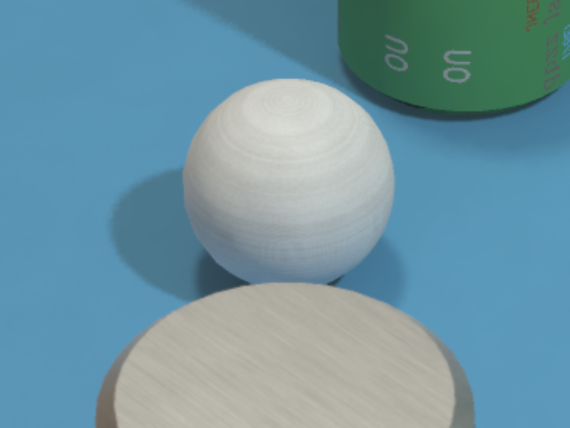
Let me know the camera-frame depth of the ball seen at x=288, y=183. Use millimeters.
About 631 mm

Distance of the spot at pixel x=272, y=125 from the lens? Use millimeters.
About 635 mm

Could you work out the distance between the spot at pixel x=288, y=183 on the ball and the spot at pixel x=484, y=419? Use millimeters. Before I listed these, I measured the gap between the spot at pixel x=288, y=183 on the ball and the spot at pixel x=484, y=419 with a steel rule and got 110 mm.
110 mm

